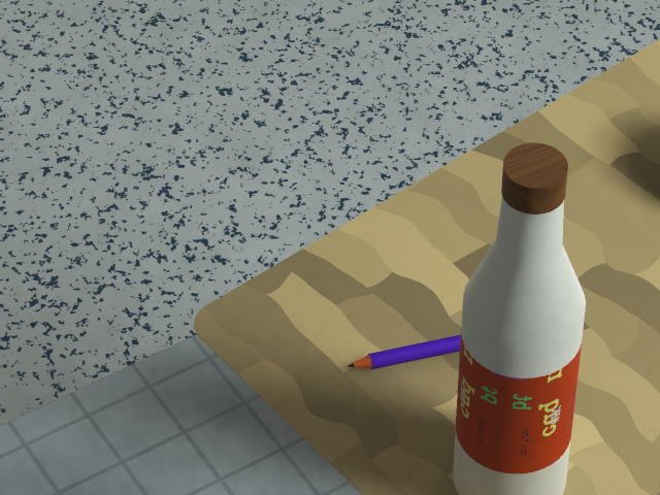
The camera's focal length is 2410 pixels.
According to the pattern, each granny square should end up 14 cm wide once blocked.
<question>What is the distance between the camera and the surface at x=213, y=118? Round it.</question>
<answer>~261 cm</answer>
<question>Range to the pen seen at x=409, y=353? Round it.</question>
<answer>~133 cm</answer>
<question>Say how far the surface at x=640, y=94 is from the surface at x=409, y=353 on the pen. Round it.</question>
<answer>~26 cm</answer>
